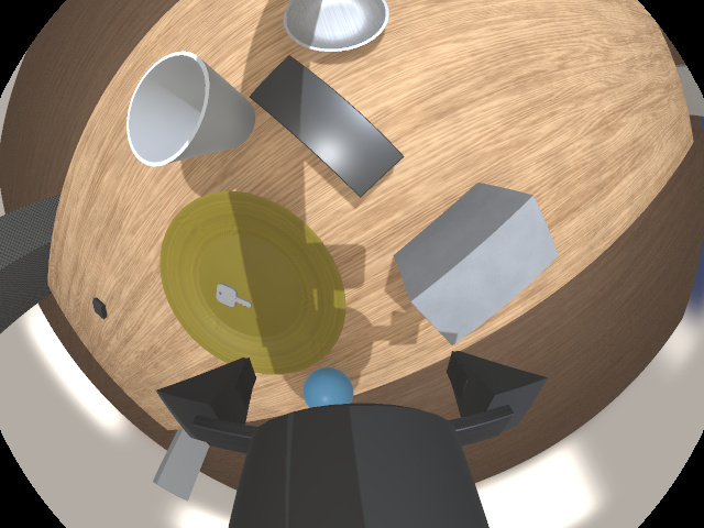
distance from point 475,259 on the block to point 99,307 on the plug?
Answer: 603 mm
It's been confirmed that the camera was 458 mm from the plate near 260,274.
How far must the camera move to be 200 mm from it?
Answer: 258 mm
